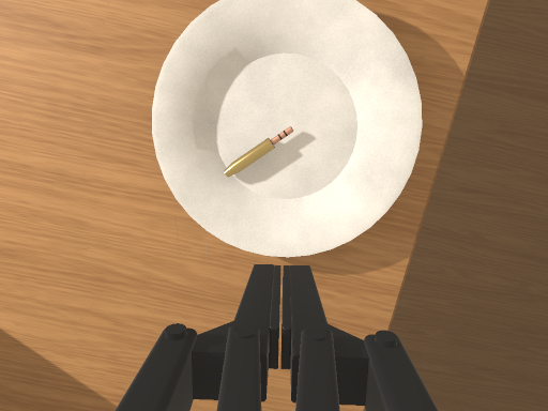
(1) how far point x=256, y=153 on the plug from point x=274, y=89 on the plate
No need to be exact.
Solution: ~0.04 meters
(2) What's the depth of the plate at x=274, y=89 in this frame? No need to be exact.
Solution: 0.22 meters.
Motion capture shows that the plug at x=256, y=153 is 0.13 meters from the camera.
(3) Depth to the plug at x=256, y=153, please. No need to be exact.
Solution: Depth: 0.13 meters.
